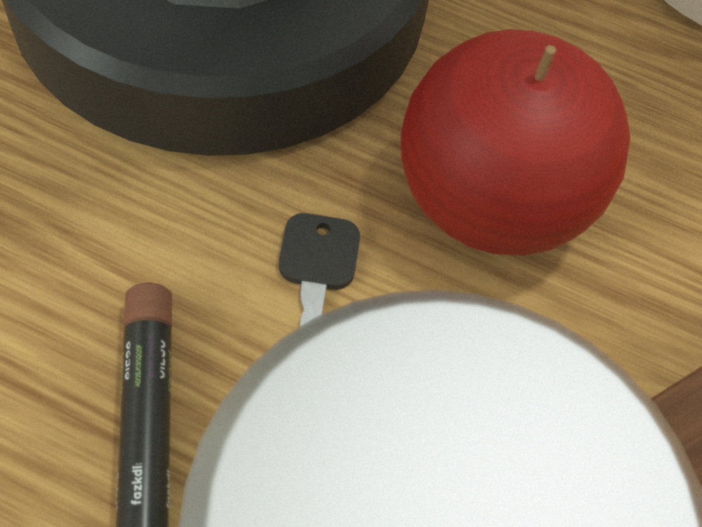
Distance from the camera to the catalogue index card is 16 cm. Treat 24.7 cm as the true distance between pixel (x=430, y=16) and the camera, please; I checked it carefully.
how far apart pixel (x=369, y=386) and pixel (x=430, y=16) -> ~16.3 cm
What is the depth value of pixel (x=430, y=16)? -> 24.7 cm
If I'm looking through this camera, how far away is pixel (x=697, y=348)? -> ~20.8 cm
